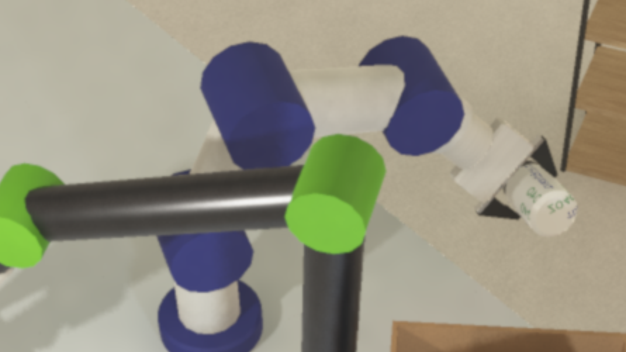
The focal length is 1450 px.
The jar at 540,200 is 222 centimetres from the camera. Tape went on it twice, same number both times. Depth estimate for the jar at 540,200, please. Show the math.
Distance from the camera = 222.0 cm (your figure)
Answer: 222.0 cm
